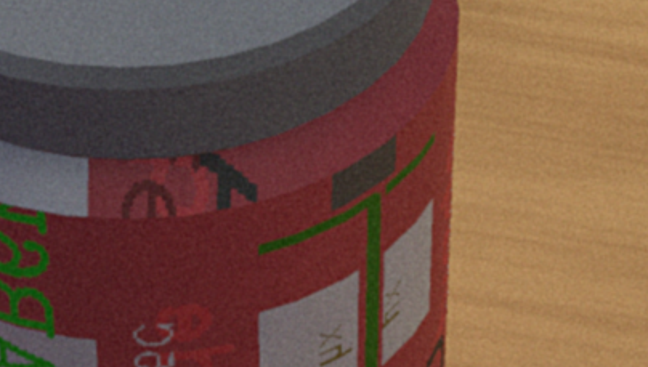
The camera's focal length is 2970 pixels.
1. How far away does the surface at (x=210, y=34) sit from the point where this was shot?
36.9 centimetres.
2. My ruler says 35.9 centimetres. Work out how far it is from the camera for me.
35.9 centimetres.
